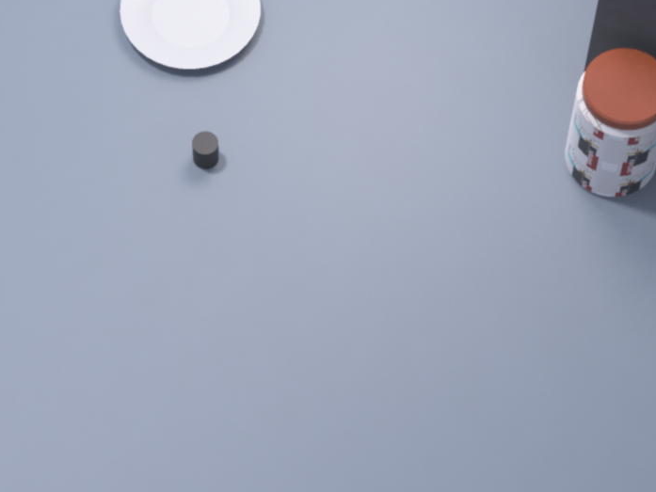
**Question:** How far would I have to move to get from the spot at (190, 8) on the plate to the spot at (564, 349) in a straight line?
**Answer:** roughly 52 cm

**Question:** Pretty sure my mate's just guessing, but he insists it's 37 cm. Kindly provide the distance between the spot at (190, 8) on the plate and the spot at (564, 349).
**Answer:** roughly 52 cm

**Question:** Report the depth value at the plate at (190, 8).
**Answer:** roughly 265 cm

